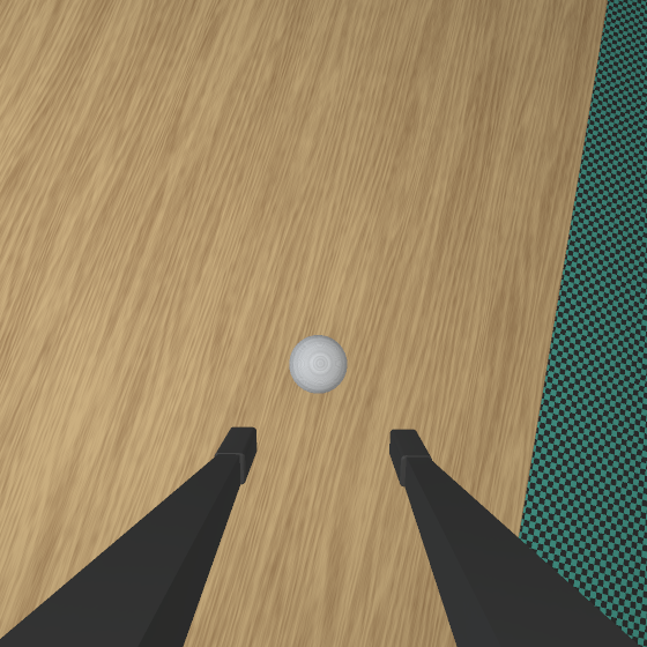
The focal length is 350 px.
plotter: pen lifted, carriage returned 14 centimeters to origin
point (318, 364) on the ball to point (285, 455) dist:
8.4 centimeters
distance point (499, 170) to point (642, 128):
131.4 centimeters
